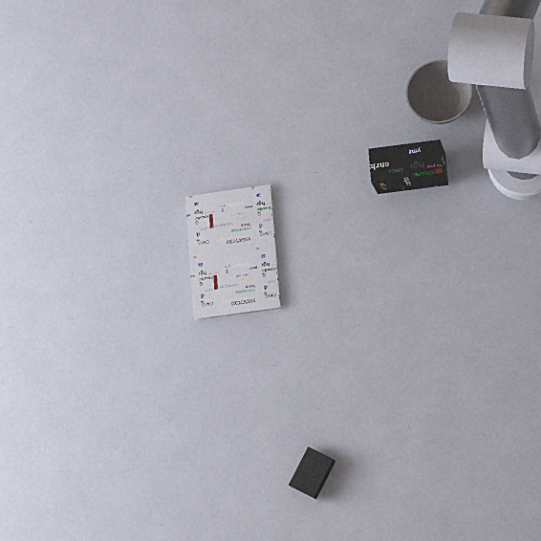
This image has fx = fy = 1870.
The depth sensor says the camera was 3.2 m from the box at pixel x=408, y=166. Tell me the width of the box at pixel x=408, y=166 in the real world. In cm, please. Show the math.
Depth ≈ 320.0 cm (from the question)
Edge pixels: (405, 144), (411, 189)
Span in the image = √((411 − 405)² + (189 − 144)²) = 45 px
True span = depth × span in the image ÷ focal length = 320.0 × 45 ÷ 1870 = 7.7 cm
